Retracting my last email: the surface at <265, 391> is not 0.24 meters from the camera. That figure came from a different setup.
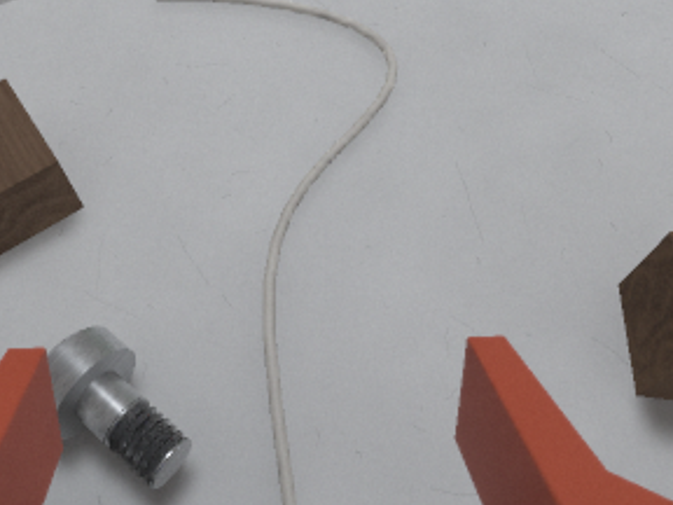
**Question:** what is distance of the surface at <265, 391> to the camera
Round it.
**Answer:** 0.19 meters.

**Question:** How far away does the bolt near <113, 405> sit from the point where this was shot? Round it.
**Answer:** 0.17 meters.

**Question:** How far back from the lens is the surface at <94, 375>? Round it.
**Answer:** 0.17 meters.

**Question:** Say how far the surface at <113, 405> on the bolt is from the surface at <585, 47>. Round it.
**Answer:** 0.22 meters.

